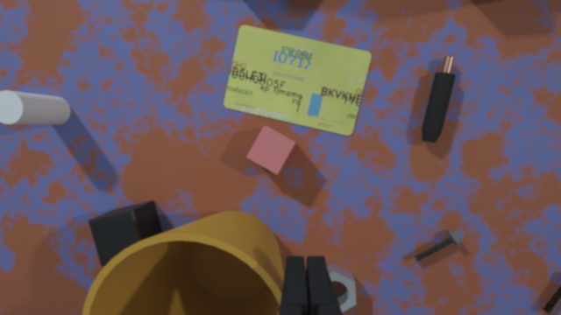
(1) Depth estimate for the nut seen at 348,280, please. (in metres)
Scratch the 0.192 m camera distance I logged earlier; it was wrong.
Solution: 0.213 m
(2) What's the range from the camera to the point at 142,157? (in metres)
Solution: 0.231 m
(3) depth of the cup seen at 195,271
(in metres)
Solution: 0.231 m
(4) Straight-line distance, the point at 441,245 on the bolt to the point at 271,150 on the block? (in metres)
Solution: 0.124 m
